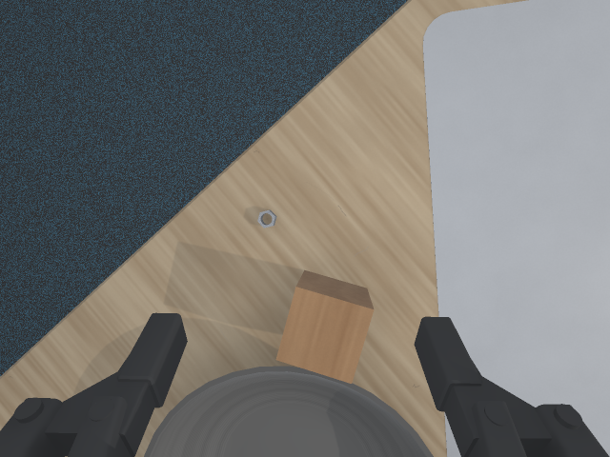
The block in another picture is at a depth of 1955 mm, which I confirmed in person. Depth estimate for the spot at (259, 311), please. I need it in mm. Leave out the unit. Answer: 201
